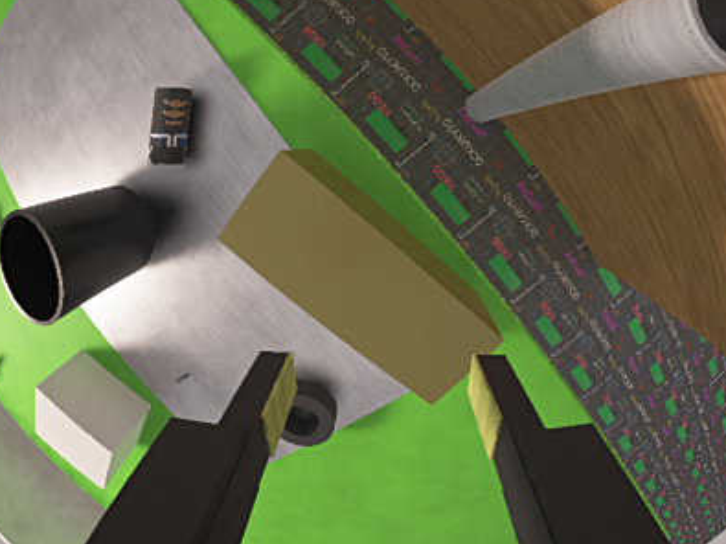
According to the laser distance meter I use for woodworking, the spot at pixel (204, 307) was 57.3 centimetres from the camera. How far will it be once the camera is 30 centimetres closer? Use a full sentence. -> That comes to 27.3 centimetres.
